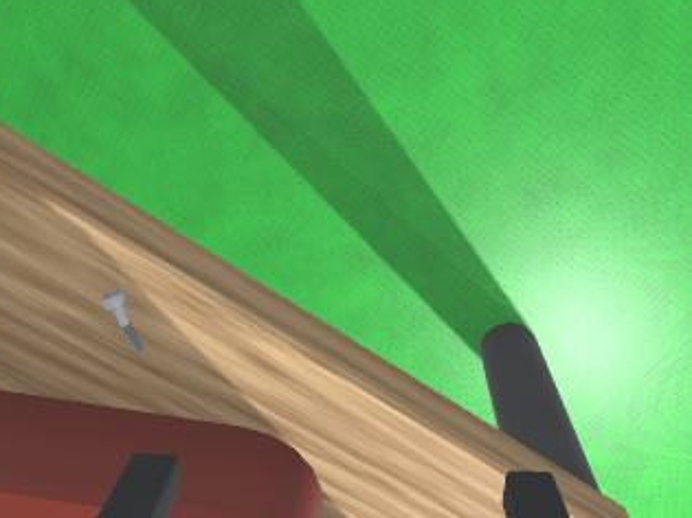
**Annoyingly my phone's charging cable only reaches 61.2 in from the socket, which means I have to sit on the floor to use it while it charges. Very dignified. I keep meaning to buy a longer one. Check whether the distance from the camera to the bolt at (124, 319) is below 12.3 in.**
yes

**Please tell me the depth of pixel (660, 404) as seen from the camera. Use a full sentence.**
In camera coordinates, pixel (660, 404) has a depth of 39.5 in.

